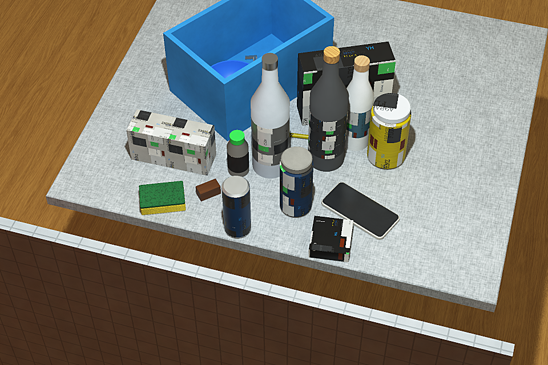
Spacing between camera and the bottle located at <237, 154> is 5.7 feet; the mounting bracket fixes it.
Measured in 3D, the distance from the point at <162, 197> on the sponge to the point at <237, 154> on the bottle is 0.5 feet.
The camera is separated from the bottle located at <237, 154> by 5.7 feet.
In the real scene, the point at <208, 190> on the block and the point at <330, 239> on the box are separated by 0.8 feet, point to point.
